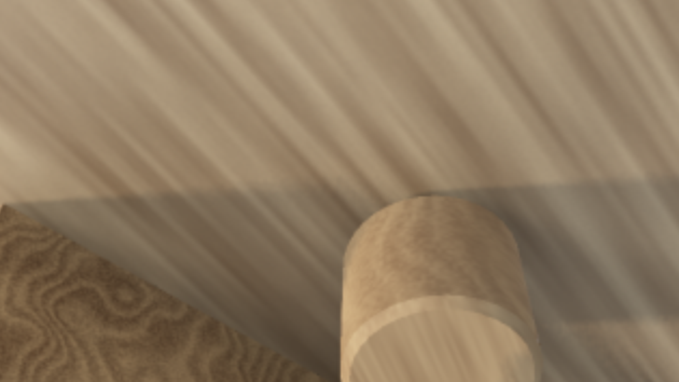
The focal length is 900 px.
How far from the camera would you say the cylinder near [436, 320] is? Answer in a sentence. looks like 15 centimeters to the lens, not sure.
The depth of the cylinder near [436, 320] is 12.3 centimeters.
